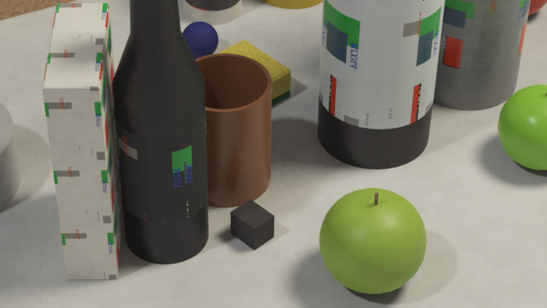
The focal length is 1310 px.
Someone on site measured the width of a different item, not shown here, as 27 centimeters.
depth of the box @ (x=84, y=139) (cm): 82
